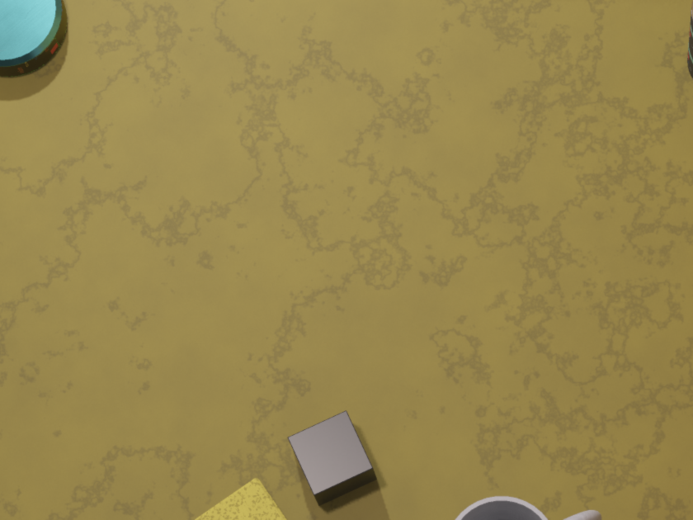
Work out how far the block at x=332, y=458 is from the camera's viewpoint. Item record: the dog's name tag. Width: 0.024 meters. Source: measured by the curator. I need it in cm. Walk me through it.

Physical size ≈ 4.6 cm
Endpoints: (302, 471), (361, 444)
Size in pixels = √((361 − 302)² + (471 − 444)²) = 65 px
Focal length ≈ 3530 px
Depth = focal length × physical size ÷ size in pixels = 3530 × 4.6 ÷ 65 = 249.8 cm
